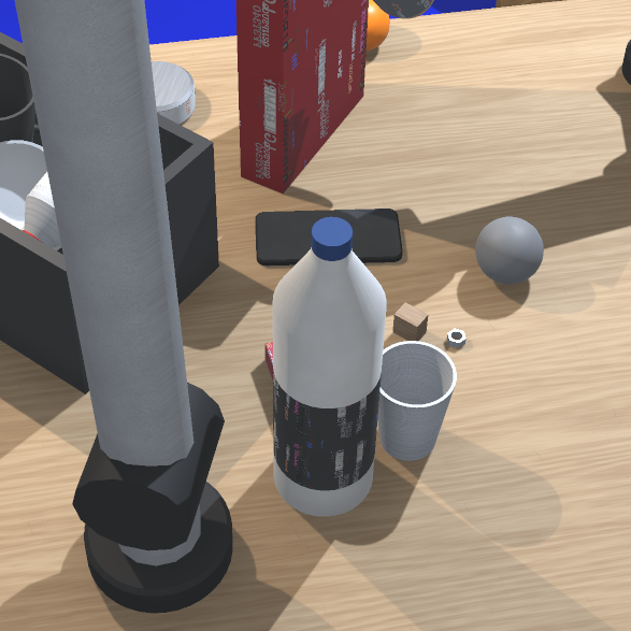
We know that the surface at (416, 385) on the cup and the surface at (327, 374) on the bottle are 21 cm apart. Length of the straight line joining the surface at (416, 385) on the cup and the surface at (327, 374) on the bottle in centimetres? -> The surface at (416, 385) on the cup and the surface at (327, 374) on the bottle are 21 cm apart.
